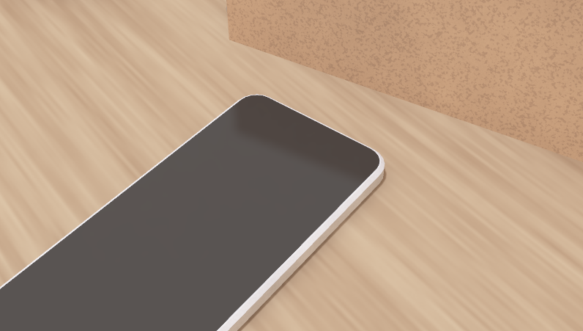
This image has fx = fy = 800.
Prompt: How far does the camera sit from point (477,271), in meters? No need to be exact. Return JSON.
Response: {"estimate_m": 0.28}

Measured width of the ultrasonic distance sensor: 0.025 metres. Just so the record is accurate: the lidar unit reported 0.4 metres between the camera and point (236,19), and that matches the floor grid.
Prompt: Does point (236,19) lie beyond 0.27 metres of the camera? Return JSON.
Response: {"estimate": true}

